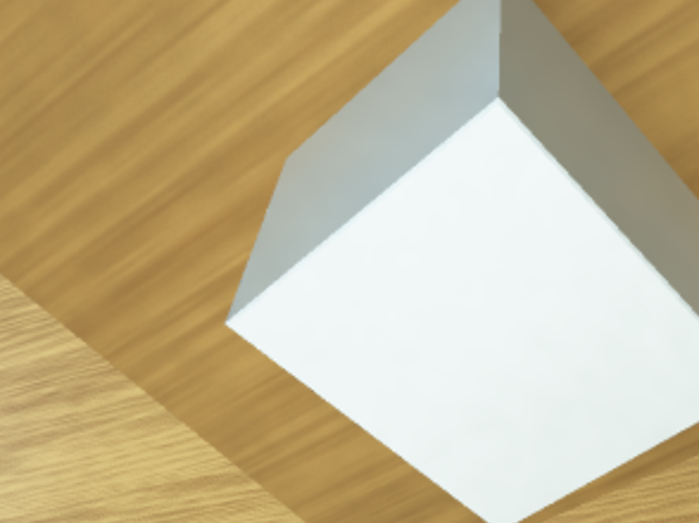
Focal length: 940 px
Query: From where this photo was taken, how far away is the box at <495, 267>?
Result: 21.8 cm or so.
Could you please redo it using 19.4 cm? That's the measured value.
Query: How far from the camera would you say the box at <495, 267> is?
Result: I'll go with the given 19.4 cm.
